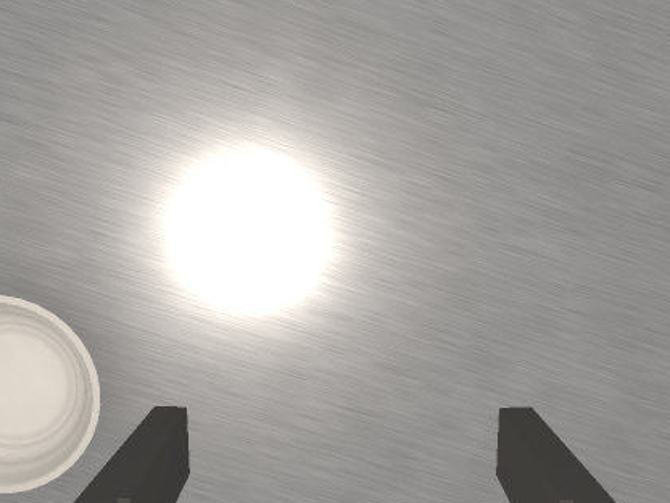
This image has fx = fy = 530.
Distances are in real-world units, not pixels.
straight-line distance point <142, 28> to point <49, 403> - 7 inches
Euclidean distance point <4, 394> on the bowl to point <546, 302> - 10 inches
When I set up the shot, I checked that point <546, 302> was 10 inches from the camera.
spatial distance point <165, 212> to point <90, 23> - 3 inches
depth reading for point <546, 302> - 10 inches
